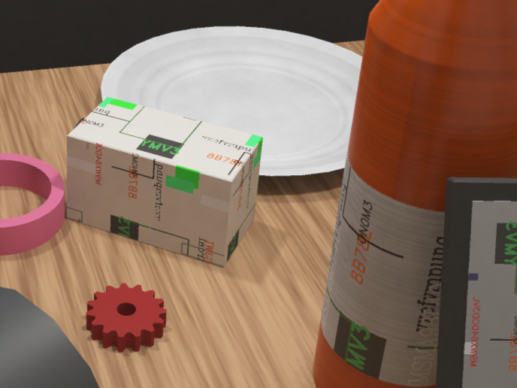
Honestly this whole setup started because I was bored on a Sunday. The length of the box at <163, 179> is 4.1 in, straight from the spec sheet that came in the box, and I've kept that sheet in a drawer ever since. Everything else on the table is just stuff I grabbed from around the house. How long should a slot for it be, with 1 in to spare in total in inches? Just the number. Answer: 5.1
